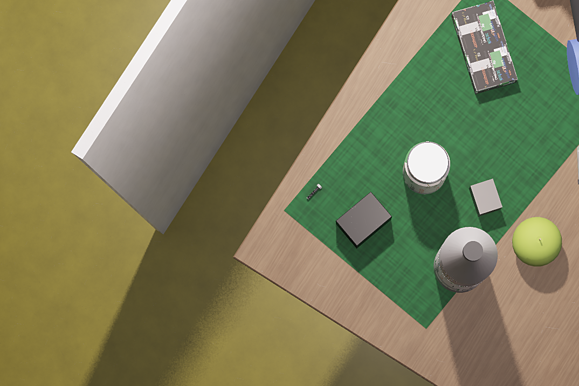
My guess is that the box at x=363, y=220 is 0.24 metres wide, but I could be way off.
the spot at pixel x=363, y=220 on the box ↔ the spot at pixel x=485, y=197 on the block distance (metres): 0.21
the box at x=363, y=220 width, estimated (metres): 0.08
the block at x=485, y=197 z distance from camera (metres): 2.9
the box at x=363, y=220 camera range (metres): 2.88
